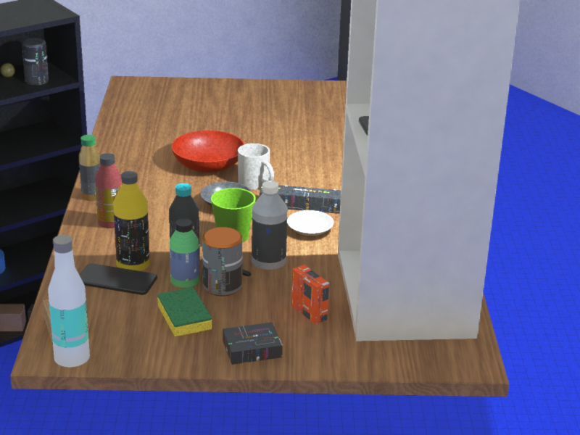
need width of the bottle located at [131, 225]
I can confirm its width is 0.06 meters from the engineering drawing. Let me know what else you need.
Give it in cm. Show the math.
True span ~ 6.0 cm (from the question)
So the width is 6.0 cm.
